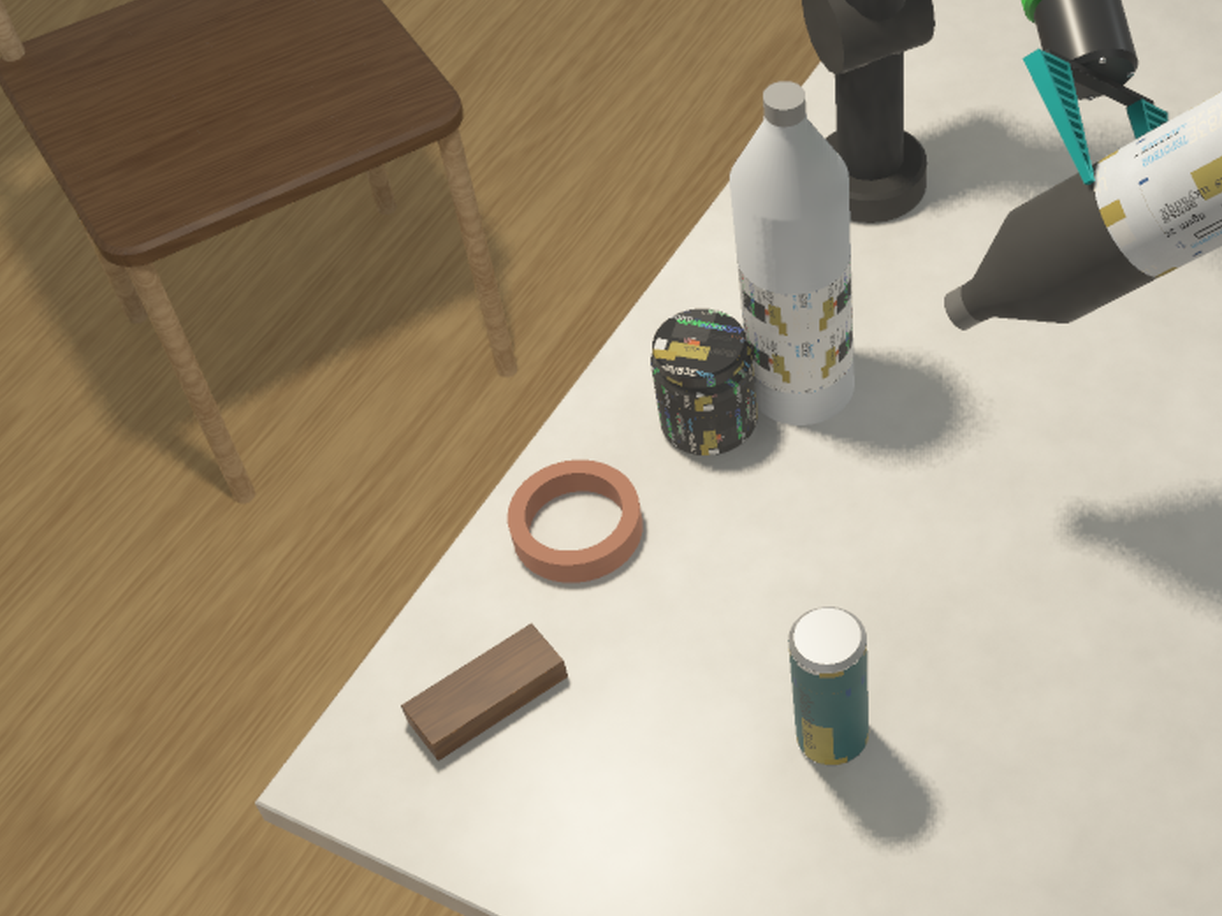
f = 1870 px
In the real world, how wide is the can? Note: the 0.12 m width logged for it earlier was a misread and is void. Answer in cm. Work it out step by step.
Distance ≈ 127.4 cm
Opposite edges: (792, 687), (867, 684)
Size in pixels = √((867 − 792)² + (687 − 684)²) = 75 px
Actual size = distance × size in pixels ÷ focal length = 127.4 × 75 ÷ 1870 = 5.1 cm
